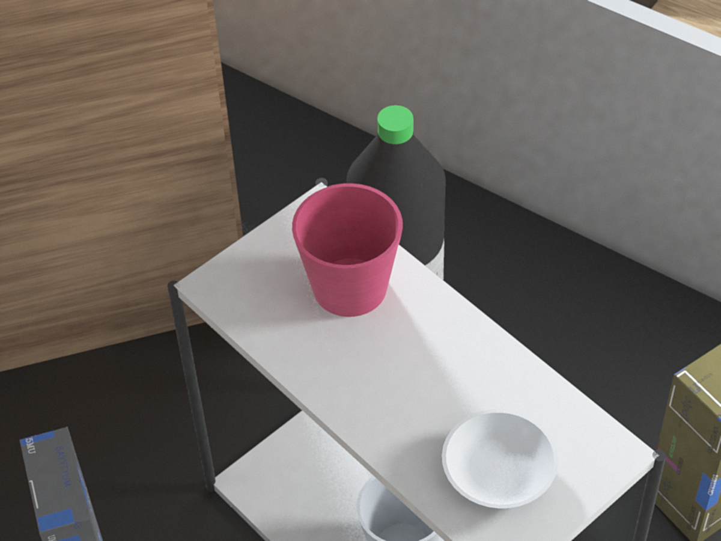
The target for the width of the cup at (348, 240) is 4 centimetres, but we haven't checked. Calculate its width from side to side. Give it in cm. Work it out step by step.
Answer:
Distance from the camera ≈ 117.6 cm
Edge pixels: (293, 236), (394, 261)
Size in the image = sqrt((394 - 293)^2 + (261 - 236)^2) = 104 px
Focal length ≈ 1580 px
True size = distance from the camera * size in the image / focal length = 117.6 * 104 / 1580 = 7.7 cm
